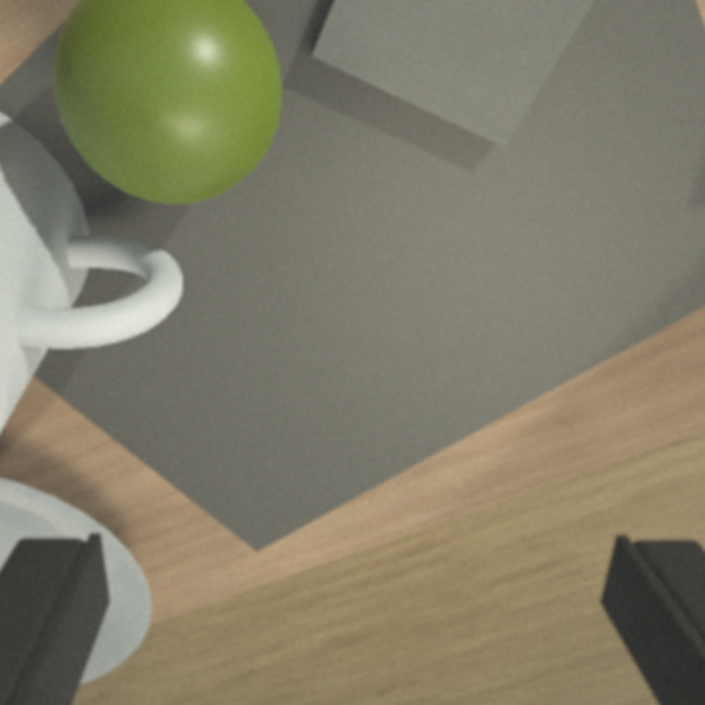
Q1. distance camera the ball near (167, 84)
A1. 13 cm

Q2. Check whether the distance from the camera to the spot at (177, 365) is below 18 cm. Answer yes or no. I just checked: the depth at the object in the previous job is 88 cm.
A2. No

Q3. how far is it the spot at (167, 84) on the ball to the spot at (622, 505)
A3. 171 cm

